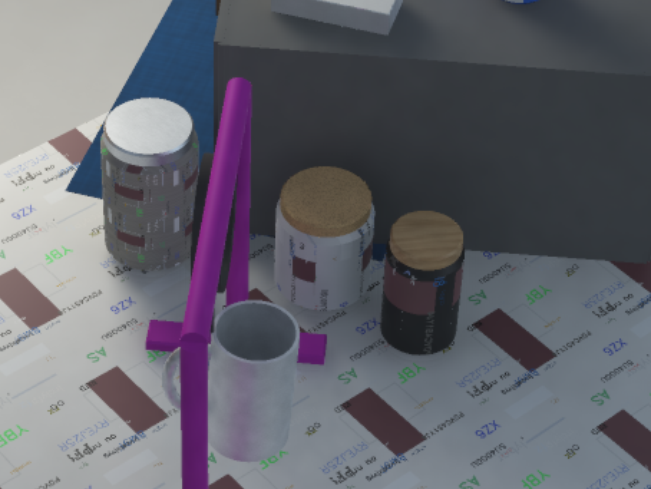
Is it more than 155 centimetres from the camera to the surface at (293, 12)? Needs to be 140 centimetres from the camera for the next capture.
yes

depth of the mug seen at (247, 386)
approx. 166 centimetres

